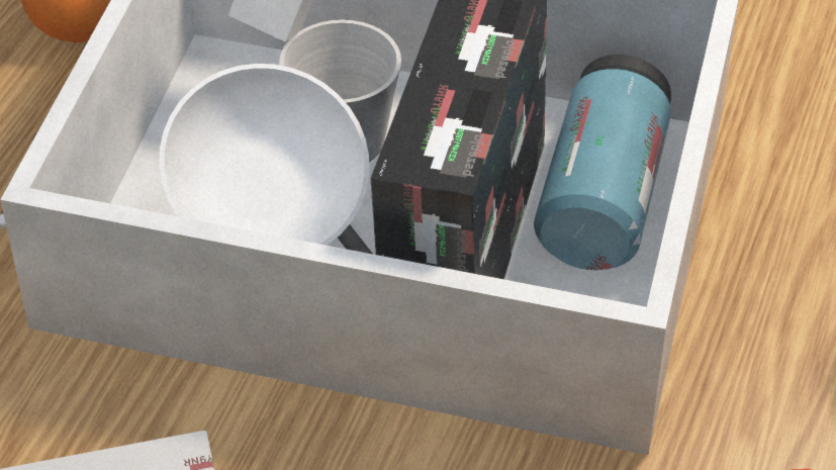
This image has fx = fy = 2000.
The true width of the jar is 0.067 metres.
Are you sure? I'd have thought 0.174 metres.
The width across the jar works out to 0.067 metres.
